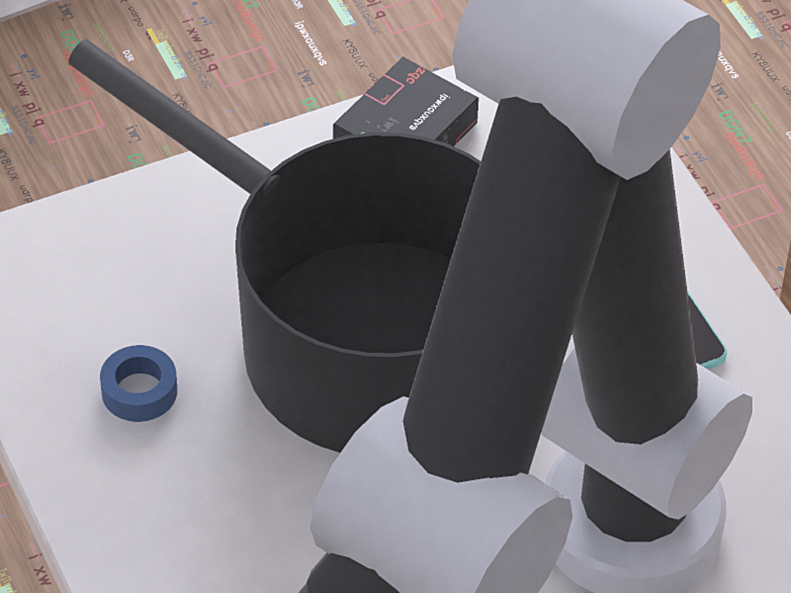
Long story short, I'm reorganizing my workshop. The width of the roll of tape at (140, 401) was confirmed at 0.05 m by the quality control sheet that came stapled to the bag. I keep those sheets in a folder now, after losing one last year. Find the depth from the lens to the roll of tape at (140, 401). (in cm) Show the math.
True size = 5.0 cm (your figure)
Edge pixels: (101, 386), (176, 380)
Size in the image = √((176 − 101)² + (386 − 380)²) = 75 px
Focal length ≈ 2870 px
Depth = focal length × true size ÷ size in the image = 2870 × 5.0 ÷ 75 = 191.3 cm
